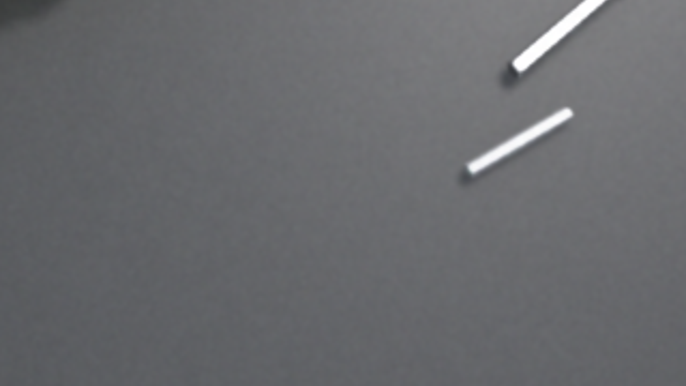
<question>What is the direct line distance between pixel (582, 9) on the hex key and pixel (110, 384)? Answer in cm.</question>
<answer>15.7 cm</answer>
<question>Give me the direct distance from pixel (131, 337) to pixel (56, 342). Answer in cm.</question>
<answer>1.6 cm</answer>
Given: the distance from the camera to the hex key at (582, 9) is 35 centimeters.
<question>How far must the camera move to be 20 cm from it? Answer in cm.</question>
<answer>15 cm</answer>
